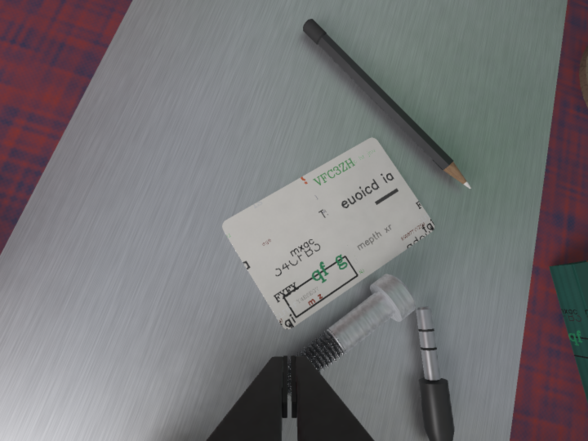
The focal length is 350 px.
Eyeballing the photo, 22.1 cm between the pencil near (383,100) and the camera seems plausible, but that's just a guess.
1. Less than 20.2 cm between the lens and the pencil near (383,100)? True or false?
true
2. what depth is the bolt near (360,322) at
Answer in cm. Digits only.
13.7
